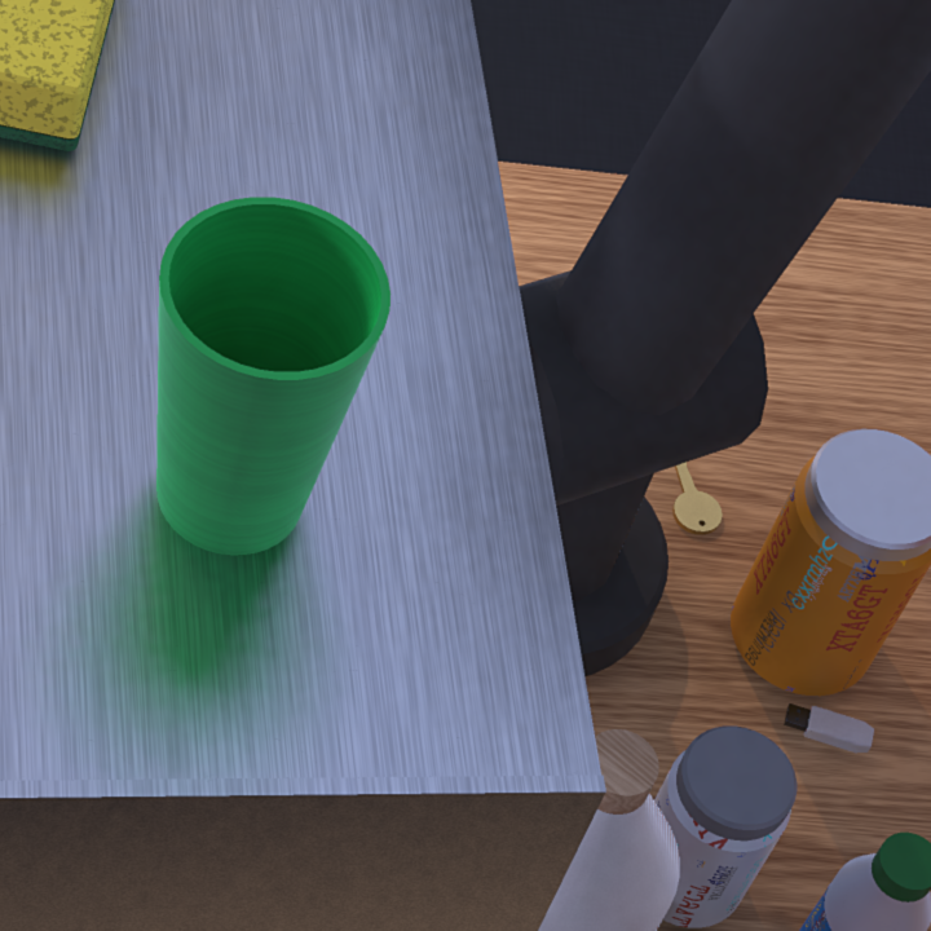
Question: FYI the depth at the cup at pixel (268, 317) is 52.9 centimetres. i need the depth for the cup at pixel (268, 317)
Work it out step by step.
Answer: Distance from the camera ≈ 52.9 cm (your figure)
Answer: 52.9 cm
